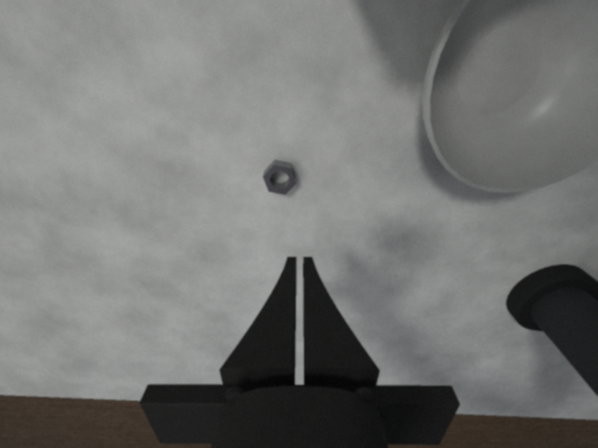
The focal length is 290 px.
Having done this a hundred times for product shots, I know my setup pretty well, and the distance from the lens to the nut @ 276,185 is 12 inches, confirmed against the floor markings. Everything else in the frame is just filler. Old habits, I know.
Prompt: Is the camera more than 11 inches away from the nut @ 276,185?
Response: Yes

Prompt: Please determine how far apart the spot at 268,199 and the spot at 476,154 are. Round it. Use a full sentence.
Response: The Euclidean distance from the spot at 268,199 to the spot at 476,154 measures 8 inches.

